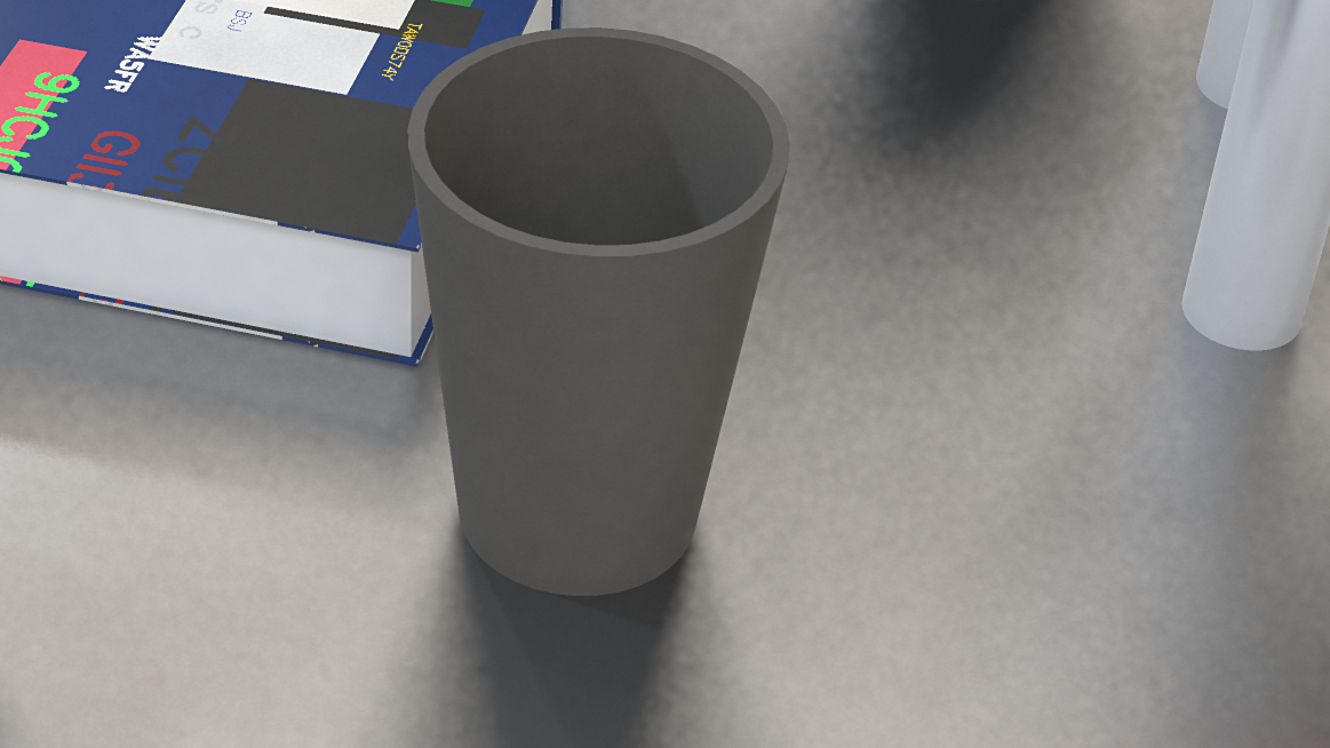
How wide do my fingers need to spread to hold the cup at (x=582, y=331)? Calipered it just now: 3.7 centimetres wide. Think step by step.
True size ≈ 3.7 cm (as stated)
No estimate is needed, so the answer is 3.7 cm.
